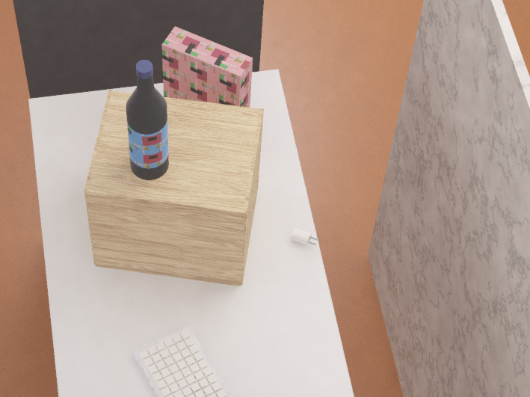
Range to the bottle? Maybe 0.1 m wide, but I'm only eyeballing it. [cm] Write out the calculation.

Physical size ≈ 7.3 cm
Endpoints: (127, 121), (167, 118)
Apparent size = √((167 - 127)² + (121 - 118)²) = 40 px
Focal length ≈ 1290 px
Depth = focal length · physical size / apparent size = 1290 · 7.3 / 40 = 235.4 cm
